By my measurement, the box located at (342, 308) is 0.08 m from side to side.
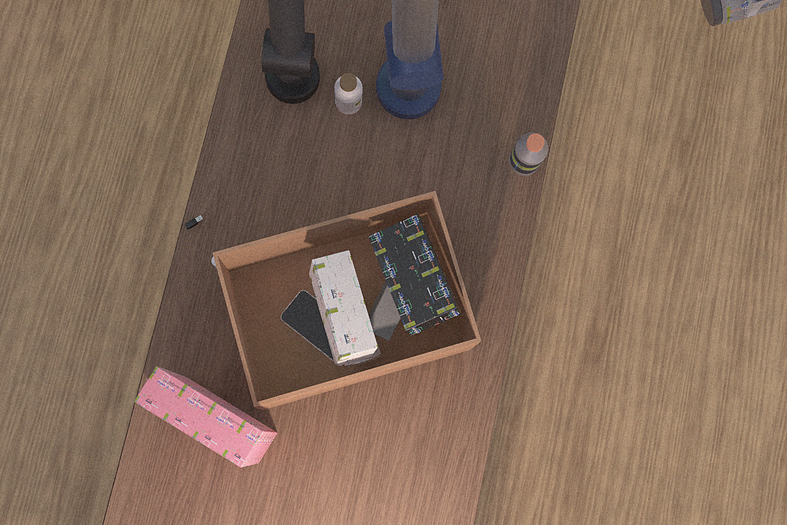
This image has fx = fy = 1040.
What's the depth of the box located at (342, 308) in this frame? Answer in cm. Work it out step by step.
True size ≈ 8.0 cm, as given
Edges: (321, 314), (364, 301)
Size in pixels = √((364 − 321)² + (314 − 301)²) = 45 px
Depth = focal length × true size / size in pixels = 1040 × 8.0 / 45 = 184.9 cm
